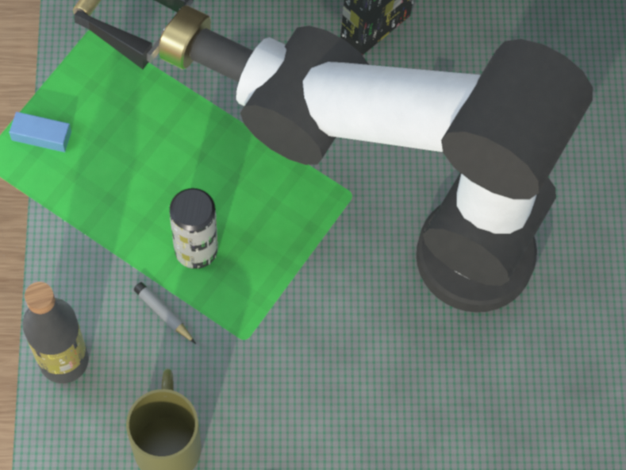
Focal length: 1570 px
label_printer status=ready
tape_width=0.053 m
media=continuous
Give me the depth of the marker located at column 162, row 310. 1.87 m
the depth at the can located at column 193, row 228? 1.78 m
